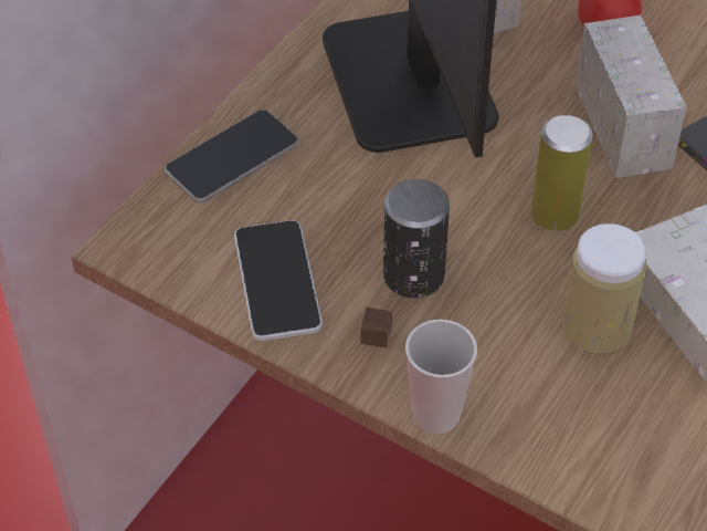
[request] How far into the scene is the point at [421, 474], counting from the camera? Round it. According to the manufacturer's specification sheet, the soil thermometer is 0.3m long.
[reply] 2.4m
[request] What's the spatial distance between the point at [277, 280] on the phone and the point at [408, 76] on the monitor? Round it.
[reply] 0.3m
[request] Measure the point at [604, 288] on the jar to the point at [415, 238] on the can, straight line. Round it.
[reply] 0.2m
